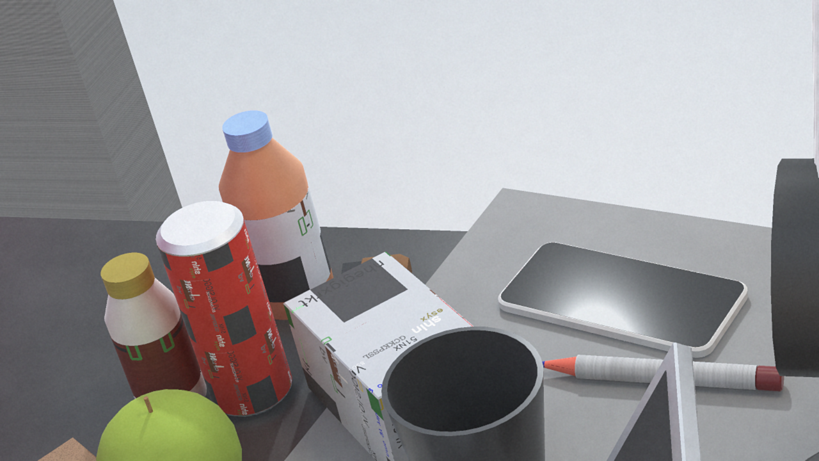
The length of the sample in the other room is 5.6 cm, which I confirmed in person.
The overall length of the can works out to 14 cm.
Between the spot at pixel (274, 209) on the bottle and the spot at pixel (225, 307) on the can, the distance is 10.1 cm.
